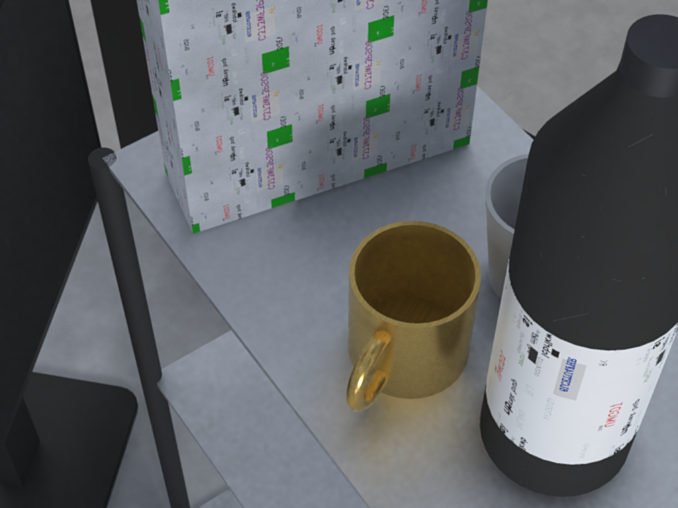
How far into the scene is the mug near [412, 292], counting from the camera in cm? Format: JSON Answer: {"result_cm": 79.5}
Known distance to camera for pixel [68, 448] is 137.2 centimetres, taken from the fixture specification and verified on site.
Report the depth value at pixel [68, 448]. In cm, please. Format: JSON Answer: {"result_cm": 137.2}
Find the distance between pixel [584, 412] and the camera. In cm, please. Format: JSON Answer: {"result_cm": 64.6}
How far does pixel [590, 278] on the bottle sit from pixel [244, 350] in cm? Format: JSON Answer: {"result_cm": 59.4}
